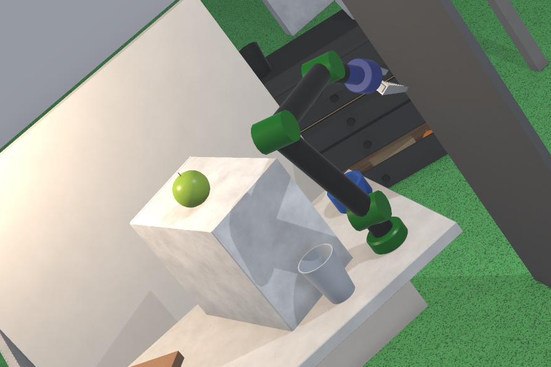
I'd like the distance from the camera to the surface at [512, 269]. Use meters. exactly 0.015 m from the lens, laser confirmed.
0.015 m can't be right. It looks like about 3.6 m.
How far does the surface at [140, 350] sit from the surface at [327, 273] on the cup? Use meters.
roughly 0.85 m
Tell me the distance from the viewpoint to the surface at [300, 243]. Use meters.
roughly 2.8 m
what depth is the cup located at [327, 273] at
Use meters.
roughly 2.73 m
